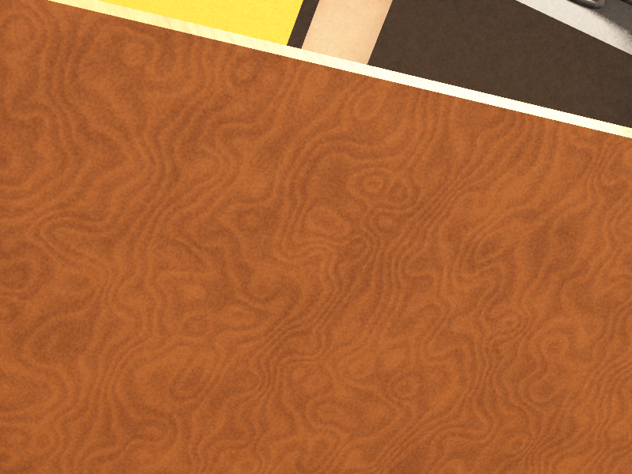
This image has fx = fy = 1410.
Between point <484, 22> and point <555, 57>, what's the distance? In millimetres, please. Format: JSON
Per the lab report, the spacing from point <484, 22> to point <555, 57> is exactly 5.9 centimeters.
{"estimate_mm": 59}
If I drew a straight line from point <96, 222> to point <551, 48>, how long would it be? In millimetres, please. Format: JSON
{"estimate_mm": 368}
